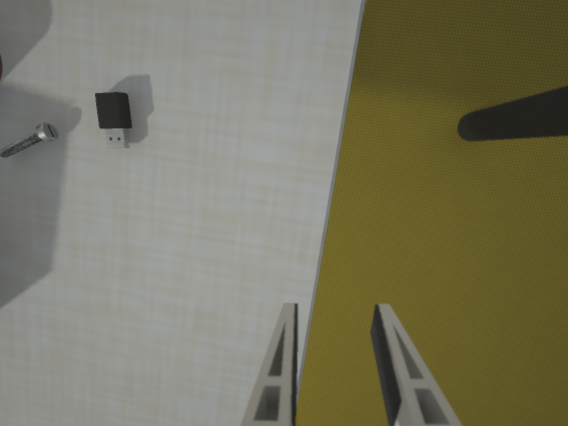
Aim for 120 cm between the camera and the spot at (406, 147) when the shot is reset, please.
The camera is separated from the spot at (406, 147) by 105.2 cm.
